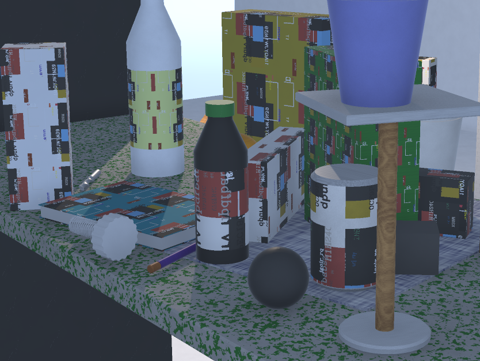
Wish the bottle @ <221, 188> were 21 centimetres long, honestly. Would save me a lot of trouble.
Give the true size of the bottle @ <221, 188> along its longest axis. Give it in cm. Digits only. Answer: 17
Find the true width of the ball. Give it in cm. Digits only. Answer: 5.5
